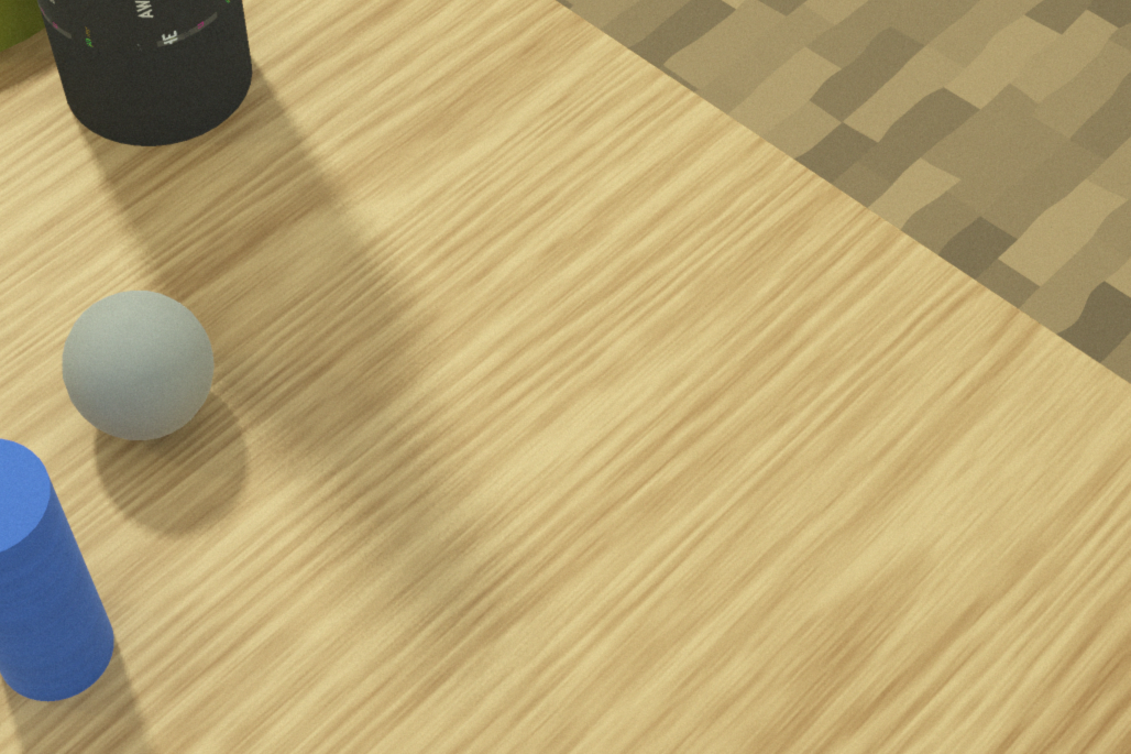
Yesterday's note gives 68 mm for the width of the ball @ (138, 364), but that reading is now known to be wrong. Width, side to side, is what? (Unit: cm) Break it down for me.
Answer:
Depth ≈ 41.7 cm
Edge pixels: (62, 365), (213, 365)
Size in pixels = 213 - 62 = 151 px
Focal length ≈ 1610 px
Actual size = depth × size in pixels / focal length = 41.7 × 151 / 1610 = 3.9 cm
